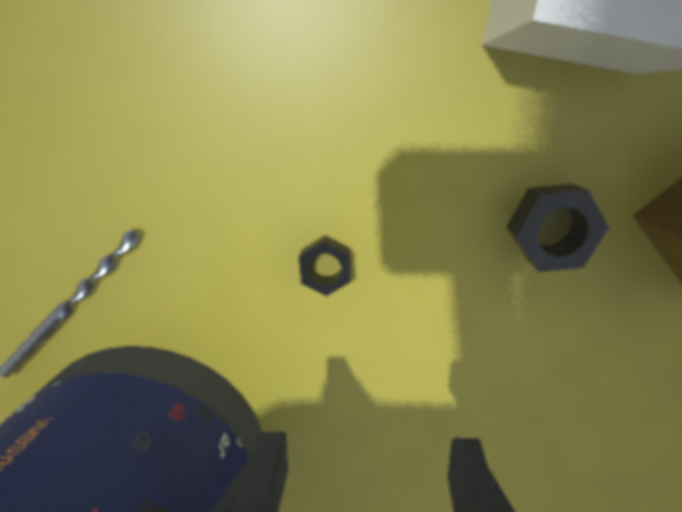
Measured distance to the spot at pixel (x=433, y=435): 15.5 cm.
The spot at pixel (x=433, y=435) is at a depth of 15.5 cm.
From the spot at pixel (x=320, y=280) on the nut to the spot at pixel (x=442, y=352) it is 4.5 cm.
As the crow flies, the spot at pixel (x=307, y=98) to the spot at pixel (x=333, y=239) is 3.7 cm.
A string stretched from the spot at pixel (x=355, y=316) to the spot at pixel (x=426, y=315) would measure 2.1 cm.
